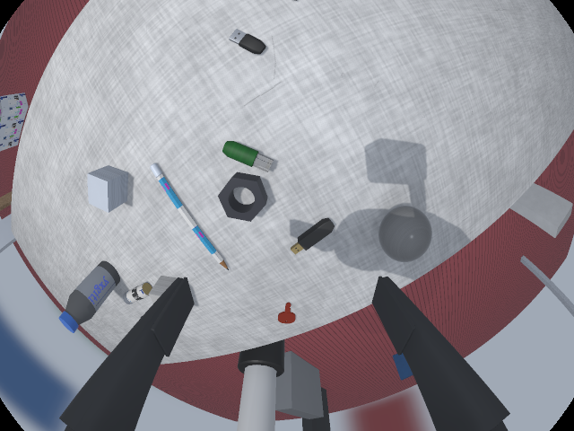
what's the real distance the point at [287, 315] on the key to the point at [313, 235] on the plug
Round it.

14 cm

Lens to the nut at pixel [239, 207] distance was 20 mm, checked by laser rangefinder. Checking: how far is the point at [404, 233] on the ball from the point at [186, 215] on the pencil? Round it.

21 cm

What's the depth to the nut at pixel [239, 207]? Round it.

About 20 cm, going by the photo. Is 20 mm a typo?

